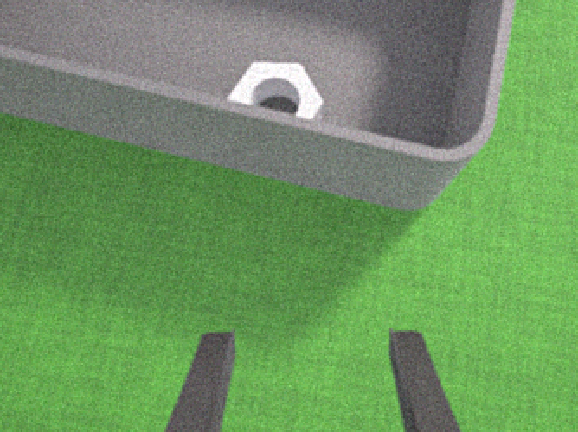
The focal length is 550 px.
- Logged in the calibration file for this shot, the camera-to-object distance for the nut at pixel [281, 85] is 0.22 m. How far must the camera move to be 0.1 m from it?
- Going by the figure you gave, it's 0.12 m.
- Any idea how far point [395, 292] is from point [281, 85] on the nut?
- 0.095 m
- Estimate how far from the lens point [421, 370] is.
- That's 0.112 m.
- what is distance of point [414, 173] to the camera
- Depth: 0.175 m.
